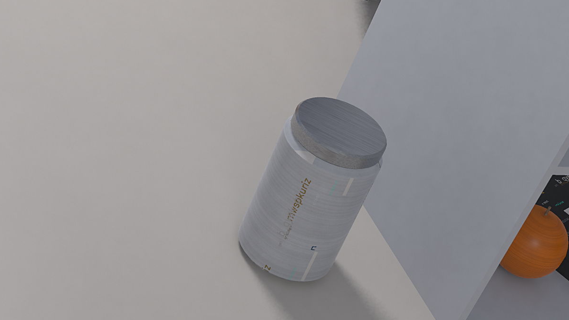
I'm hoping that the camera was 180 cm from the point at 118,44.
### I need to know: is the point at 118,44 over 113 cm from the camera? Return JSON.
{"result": true}

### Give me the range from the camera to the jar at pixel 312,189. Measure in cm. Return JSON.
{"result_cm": 105.8}

